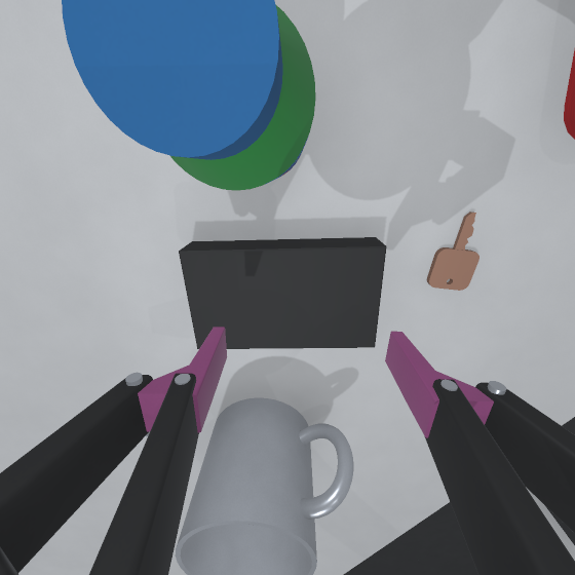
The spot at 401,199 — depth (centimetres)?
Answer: 16 cm
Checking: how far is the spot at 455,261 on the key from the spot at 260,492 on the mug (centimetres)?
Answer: 18.1 cm
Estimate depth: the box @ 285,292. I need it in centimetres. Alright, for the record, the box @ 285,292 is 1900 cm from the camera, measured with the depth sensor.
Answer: I think there's been a mix-up: it looks like 16 cm, not 1900 cm.
